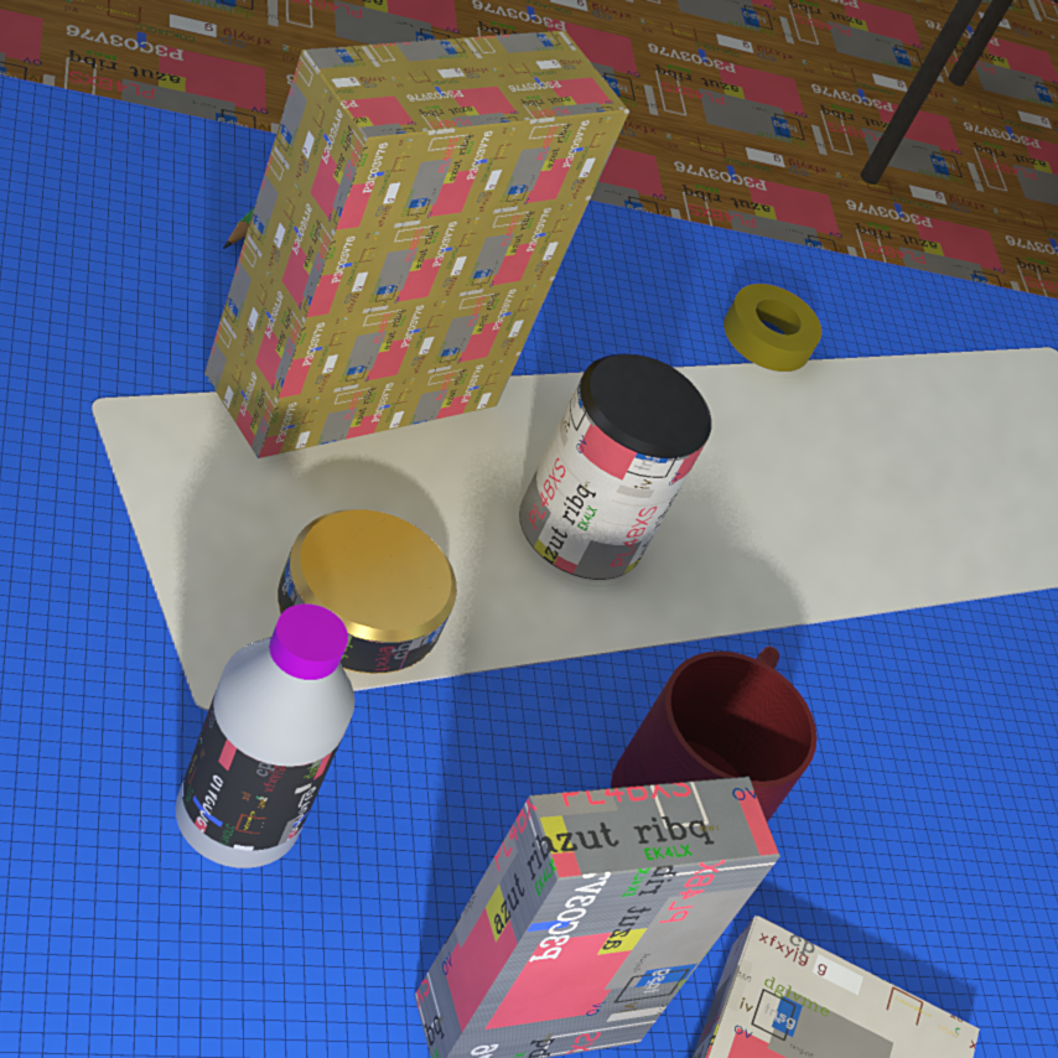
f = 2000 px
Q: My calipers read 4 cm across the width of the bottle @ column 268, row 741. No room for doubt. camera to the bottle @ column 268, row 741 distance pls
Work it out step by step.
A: Actual span = 4.0 cm, as given
Edge pixels: (209, 708), (330, 761)
Apparent span = sqrt((330 - 209)^2 + (761 - 708)^2) = 132 px
Depth = focal length * actual span / apparent span = 2000 * 4.0 / 132 = 60.6 cm
